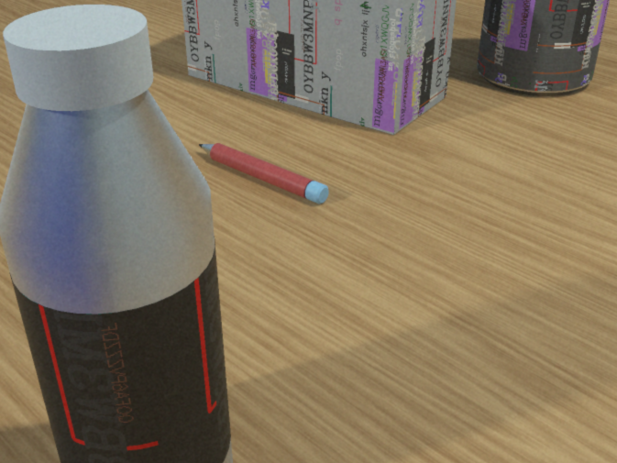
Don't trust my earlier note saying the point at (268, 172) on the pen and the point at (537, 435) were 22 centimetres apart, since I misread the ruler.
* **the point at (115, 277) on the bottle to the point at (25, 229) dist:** 2 centimetres
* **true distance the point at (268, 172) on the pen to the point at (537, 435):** 19 centimetres
